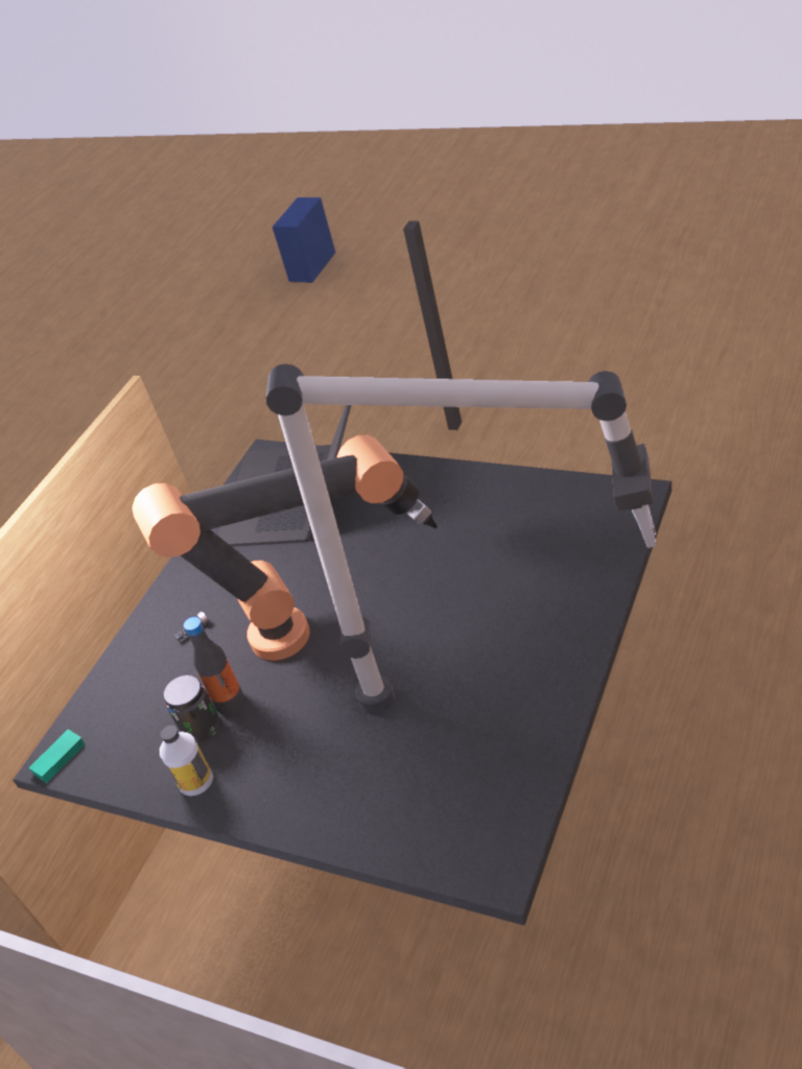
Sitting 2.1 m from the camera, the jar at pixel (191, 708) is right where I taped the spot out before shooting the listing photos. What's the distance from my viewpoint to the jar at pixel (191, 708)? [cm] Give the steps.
Depth ≈ 210.0 cm (your figure)
Answer: 210.0 cm
